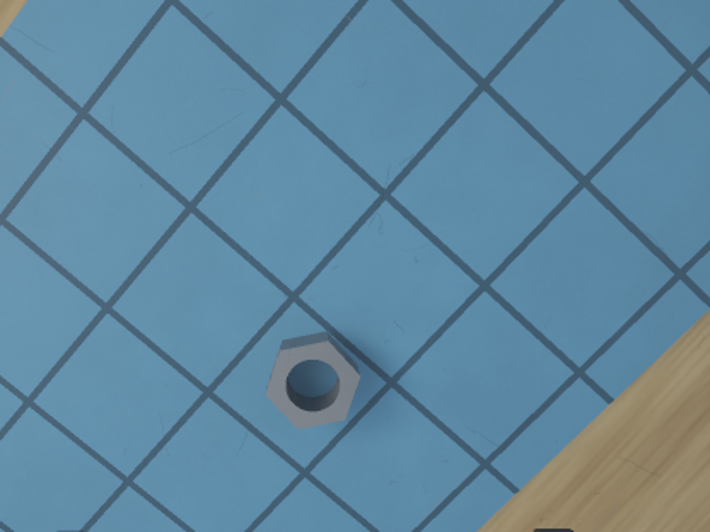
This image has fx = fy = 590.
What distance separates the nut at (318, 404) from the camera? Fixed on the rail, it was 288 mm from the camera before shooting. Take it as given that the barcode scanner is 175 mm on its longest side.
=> 288 mm
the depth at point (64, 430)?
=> ~291 mm
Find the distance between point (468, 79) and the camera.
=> ~290 mm
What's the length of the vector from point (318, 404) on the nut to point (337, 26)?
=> ~181 mm
